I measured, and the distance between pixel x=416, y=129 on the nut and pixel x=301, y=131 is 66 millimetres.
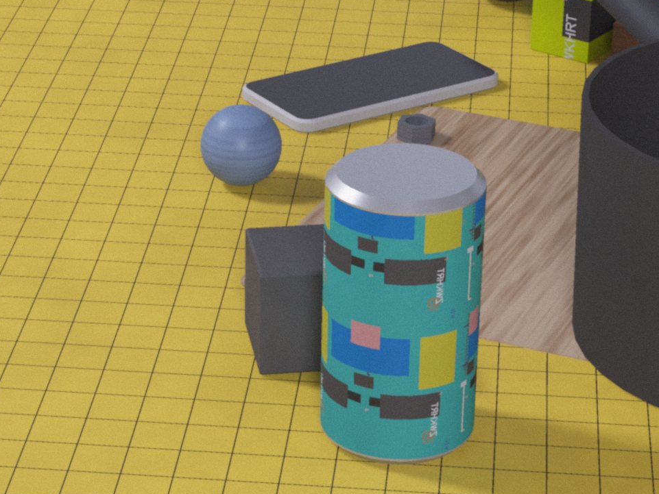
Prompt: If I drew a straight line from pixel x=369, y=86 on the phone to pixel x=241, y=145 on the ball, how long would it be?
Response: Approximately 157 millimetres

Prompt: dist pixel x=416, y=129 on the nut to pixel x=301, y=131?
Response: 66 millimetres

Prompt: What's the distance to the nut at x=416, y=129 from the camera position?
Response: Approximately 1311 millimetres

